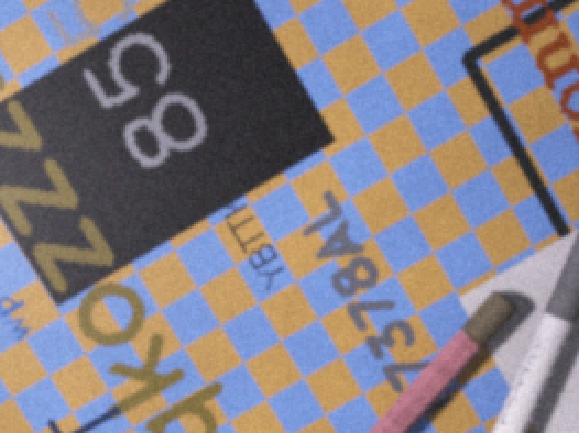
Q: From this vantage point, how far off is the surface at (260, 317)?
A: 0.161m from the camera.
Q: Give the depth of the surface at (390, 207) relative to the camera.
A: Roughly 0.158m from the viewpoint.
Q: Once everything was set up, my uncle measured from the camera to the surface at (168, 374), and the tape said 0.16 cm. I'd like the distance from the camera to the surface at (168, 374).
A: It looks closer to 0.164m, so I'd double-check that 0.16 cm.
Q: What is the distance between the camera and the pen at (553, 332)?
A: The camera is 0.146m from the pen at (553, 332).
